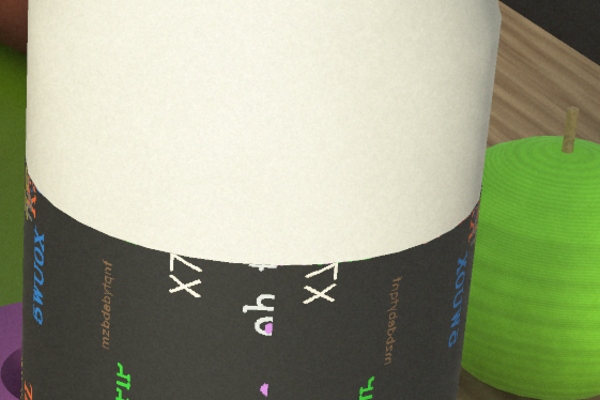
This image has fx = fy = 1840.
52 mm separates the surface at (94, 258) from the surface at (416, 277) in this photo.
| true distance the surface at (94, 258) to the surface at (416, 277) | 52 mm |
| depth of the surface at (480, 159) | 309 mm |
